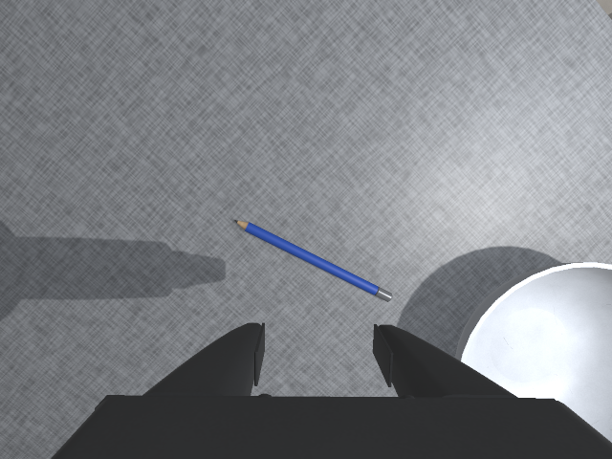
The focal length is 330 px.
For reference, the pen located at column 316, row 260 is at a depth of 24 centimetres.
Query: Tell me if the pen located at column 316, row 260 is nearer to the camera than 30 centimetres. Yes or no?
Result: yes
